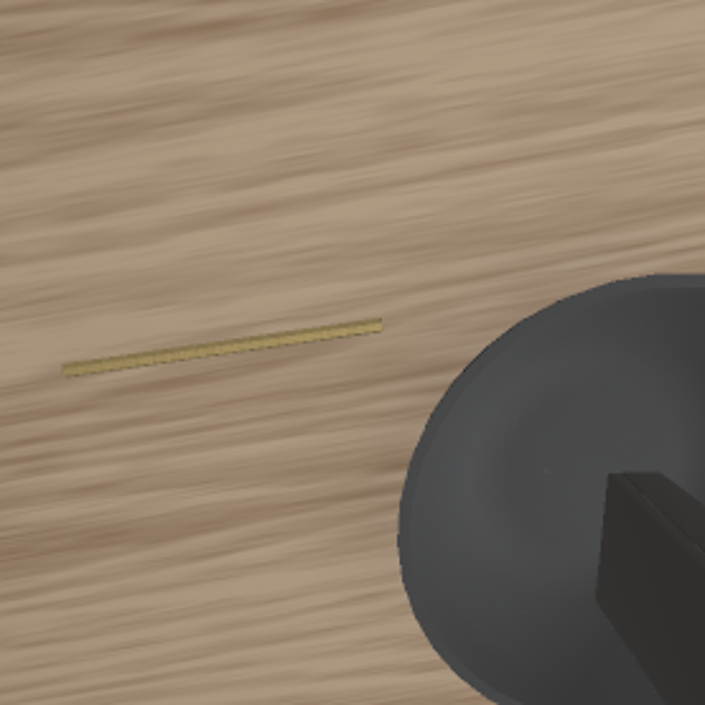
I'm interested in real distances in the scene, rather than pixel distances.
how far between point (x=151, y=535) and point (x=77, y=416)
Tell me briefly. About 3.9 cm apart.
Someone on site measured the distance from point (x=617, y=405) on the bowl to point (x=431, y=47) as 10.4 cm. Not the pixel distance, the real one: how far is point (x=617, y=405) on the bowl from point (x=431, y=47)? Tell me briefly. That's given as 10.4 cm.
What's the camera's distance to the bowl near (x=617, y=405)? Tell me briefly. 21.2 cm from the camera.
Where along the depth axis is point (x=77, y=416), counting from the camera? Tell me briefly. 19.6 cm.
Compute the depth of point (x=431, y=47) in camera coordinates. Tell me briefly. The camera is 18.5 cm from point (x=431, y=47).
